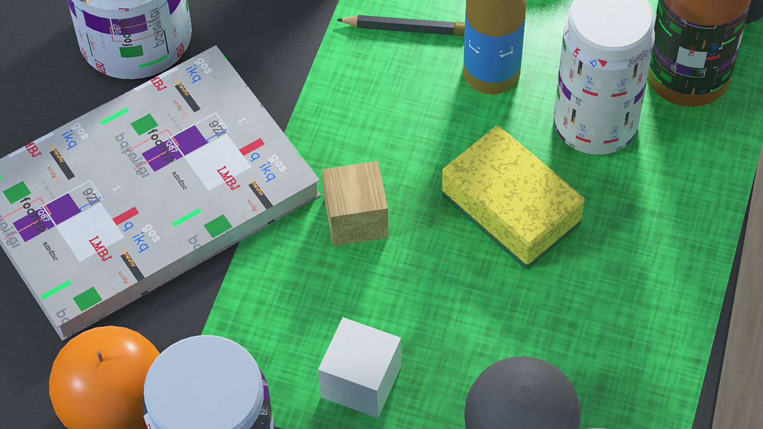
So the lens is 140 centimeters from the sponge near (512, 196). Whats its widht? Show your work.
Depth ≈ 140.0 cm, as given
Edges: (481, 230), (542, 162)
Apparent size = √((542 − 481)² + (230 − 162)²) = 91 px
Focal length ≈ 1820 px
Actual size = depth × apparent size / focal length = 140.0 × 91 / 1820 = 7.0 cm
